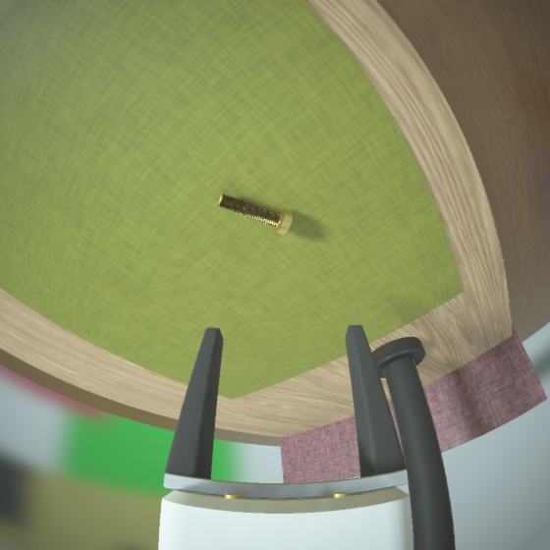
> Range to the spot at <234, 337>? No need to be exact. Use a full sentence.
The z-distance from the camera to the spot at <234, 337> is 30 cm.
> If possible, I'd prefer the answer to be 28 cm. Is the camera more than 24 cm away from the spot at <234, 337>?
yep
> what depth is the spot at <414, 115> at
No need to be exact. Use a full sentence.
The spot at <414, 115> sits 14 cm from the camera.
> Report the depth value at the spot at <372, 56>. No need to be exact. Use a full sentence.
Measured from the camera, the spot at <372, 56> is 12 cm away.
